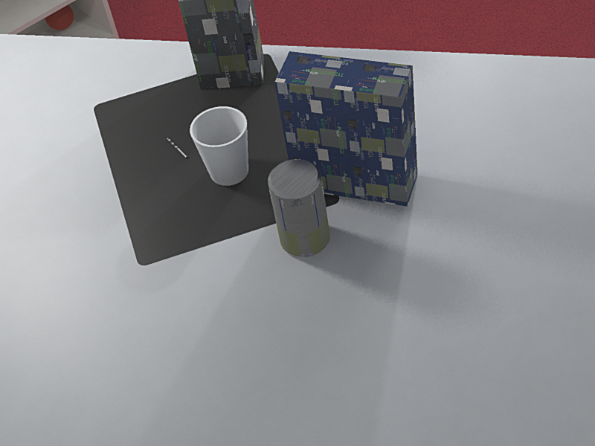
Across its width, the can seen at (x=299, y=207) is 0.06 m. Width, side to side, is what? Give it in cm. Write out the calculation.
True span ≈ 6.0 cm (as stated)
There's nothing to calculate: the width is 6.0 cm.
